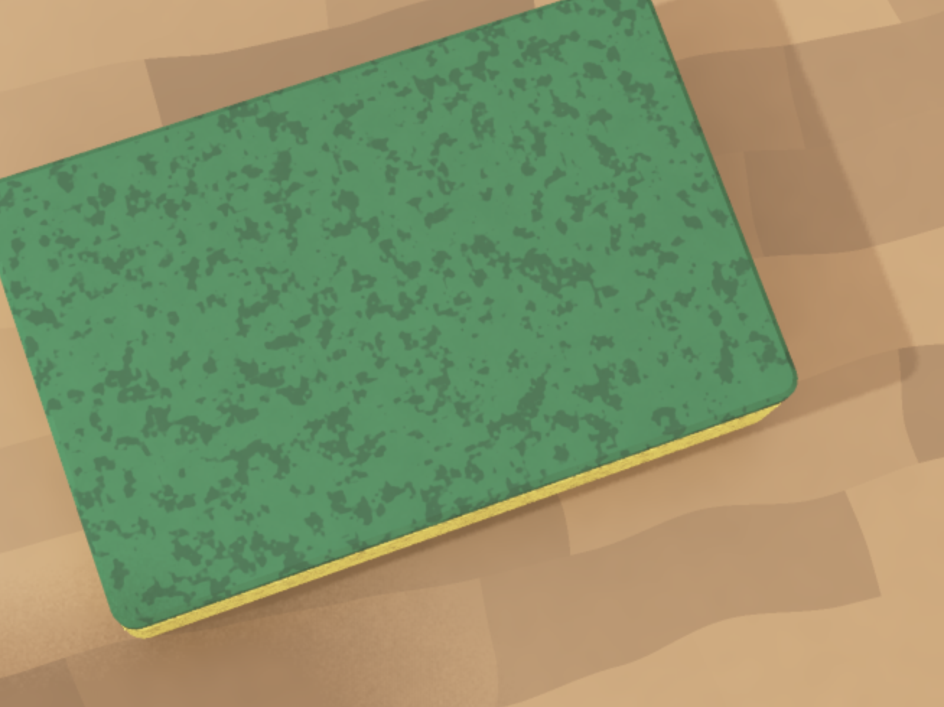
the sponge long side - 11cm.
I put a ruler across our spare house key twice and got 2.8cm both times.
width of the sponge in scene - 7.3cm.
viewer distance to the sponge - 34.4cm.
